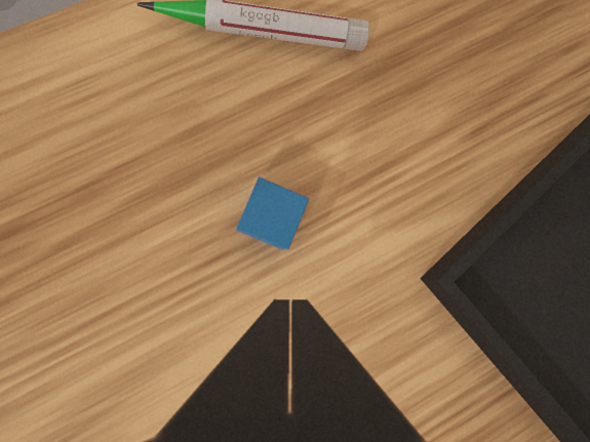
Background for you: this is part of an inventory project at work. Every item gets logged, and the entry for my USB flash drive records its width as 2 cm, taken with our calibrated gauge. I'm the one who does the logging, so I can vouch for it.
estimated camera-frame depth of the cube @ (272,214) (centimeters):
20
